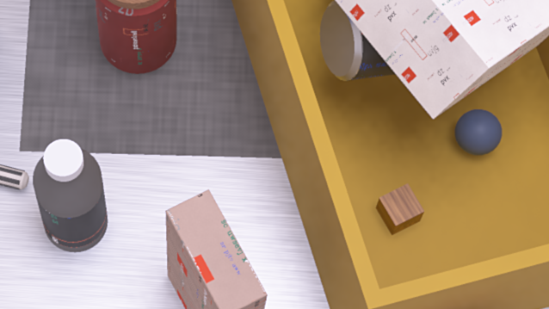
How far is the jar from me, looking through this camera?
About 1.3 metres

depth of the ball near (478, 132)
About 1.37 metres

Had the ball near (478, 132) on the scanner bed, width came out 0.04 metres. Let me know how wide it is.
0.04 metres

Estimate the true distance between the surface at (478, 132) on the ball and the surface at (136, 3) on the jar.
About 0.33 metres

